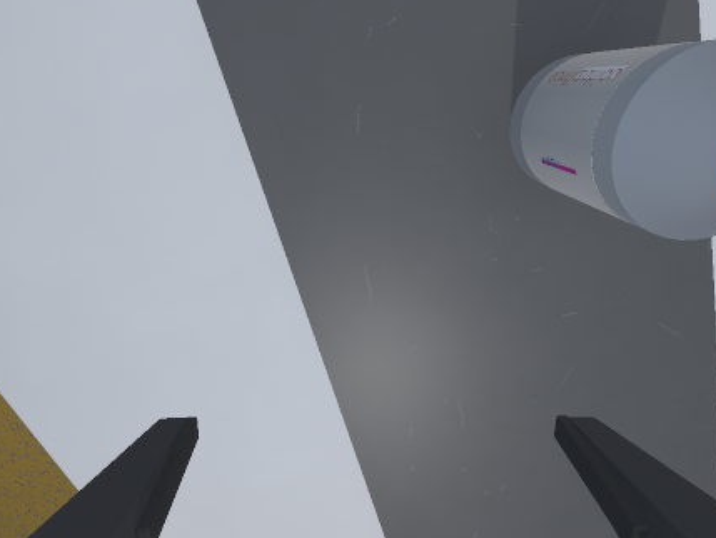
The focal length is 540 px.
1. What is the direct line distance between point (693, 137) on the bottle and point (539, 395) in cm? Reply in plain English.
Roughly 19.5 centimeters in a straight line.
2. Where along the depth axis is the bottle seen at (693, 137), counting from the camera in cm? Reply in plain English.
Somewhere near 15.6 centimeters.
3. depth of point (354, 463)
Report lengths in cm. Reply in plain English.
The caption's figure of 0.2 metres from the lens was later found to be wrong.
32.4 centimeters or so.
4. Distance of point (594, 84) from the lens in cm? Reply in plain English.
Point (594, 84) sits about 19.6 centimeters away.
